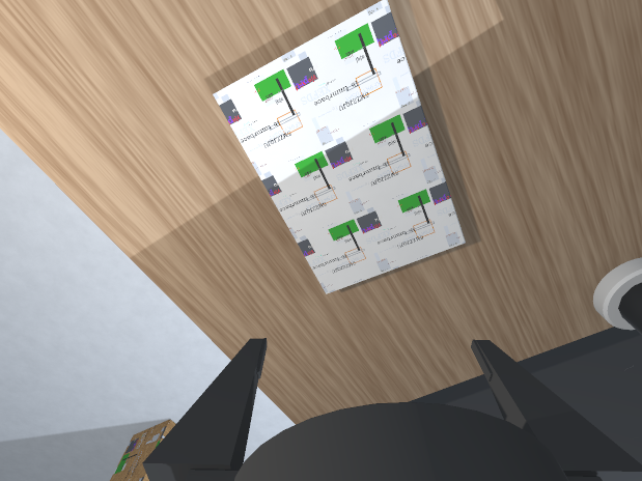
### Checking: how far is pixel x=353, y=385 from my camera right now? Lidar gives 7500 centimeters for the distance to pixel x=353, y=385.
7500 centimeters can't be right. It looks like about 49.7 centimeters.

